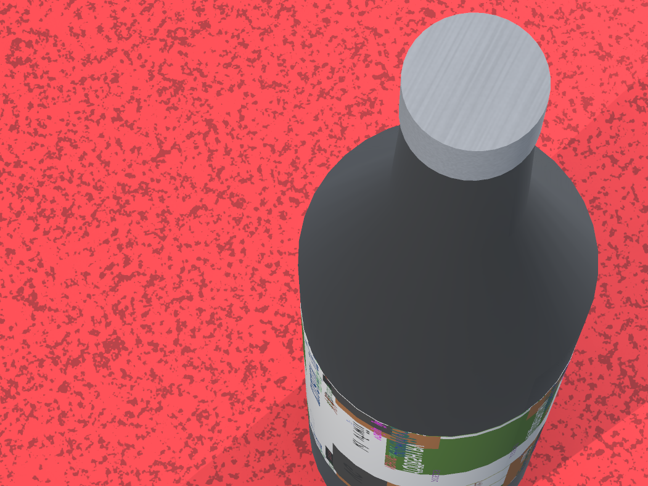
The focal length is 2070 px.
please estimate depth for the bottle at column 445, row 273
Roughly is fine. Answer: approx. 47 centimetres
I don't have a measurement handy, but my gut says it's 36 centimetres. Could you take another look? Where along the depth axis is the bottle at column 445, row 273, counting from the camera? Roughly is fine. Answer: approx. 47 centimetres
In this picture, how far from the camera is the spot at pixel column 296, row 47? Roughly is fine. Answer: approx. 74 centimetres
